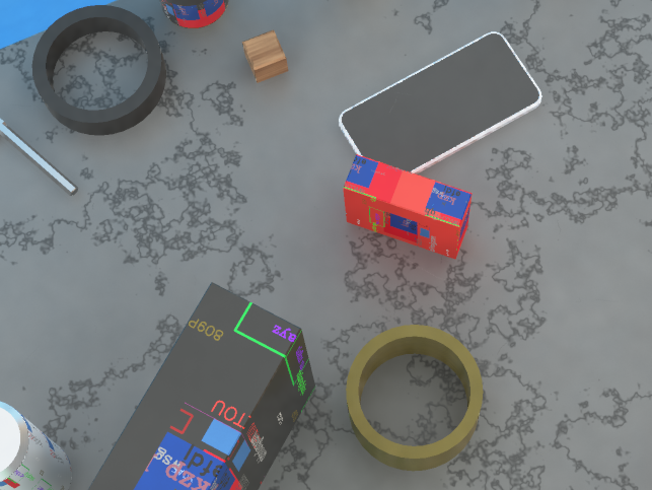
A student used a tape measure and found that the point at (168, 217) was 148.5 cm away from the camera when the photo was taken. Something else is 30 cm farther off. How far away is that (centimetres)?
That would be 178.5 cm.
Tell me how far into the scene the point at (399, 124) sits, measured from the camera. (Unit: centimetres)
149.3 cm.
